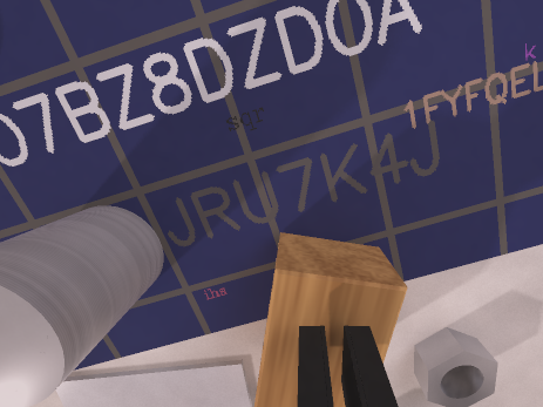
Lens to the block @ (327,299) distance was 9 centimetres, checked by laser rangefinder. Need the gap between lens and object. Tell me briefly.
I'll go with the given 9 centimetres.
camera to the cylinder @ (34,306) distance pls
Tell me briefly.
The camera is 7 centimetres from the cylinder @ (34,306).
